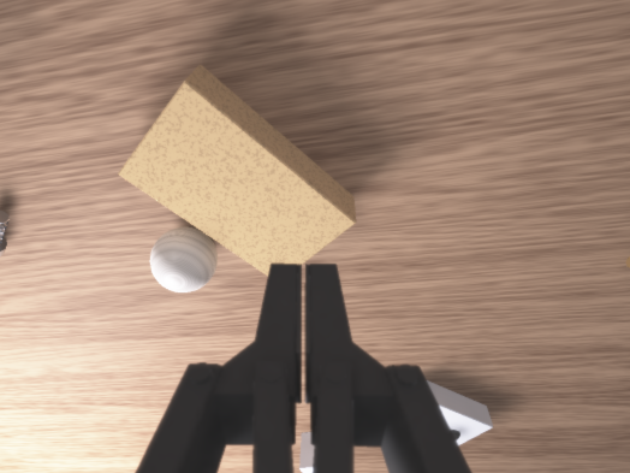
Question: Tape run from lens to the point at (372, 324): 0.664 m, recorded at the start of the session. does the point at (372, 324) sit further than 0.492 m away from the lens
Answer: yes

